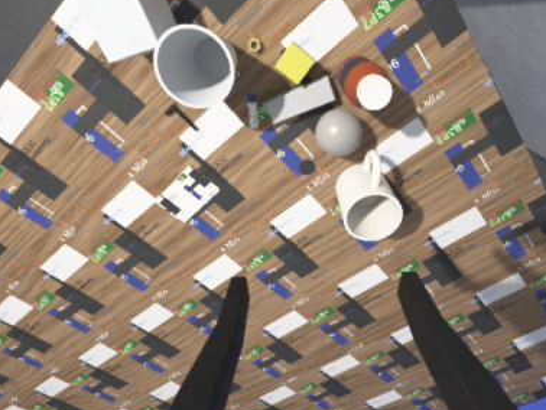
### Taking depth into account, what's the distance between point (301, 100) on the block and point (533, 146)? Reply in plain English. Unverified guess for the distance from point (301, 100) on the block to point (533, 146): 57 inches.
51.1 inches

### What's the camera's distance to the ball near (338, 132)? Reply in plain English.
The ball near (338, 132) sits about 13.2 inches away.

